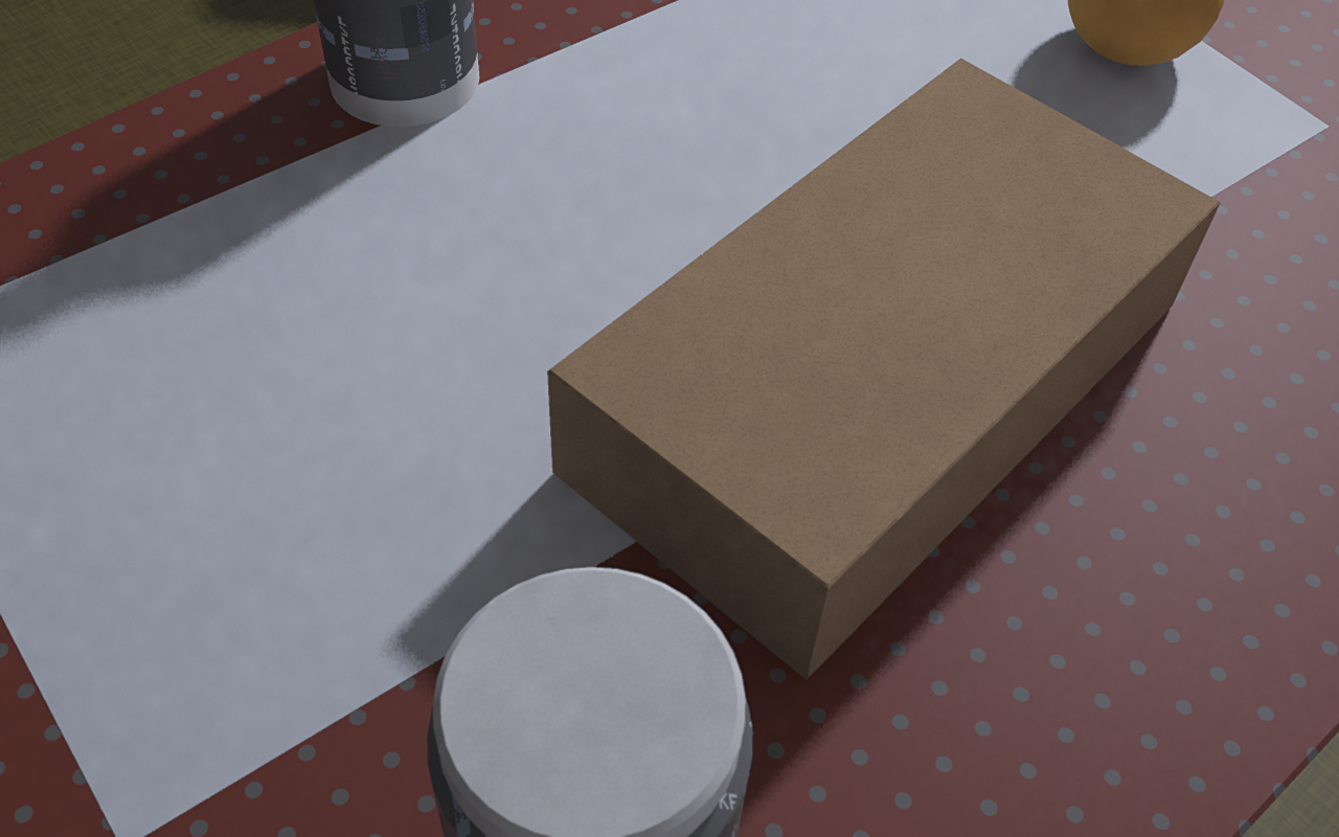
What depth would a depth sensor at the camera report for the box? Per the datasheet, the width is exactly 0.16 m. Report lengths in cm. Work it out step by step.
Physical size: about 16.0 cm (given)
Endpoints: (758, 211), (1016, 464)
Apparent size = sqrt((1016 - 758)^2 + (464 - 211)^2) = 361 px
Focal length: about 1410 px
Depth = focal length * physical size / apparent size = 1410 * 16.0 / 361 = 62.5 cm
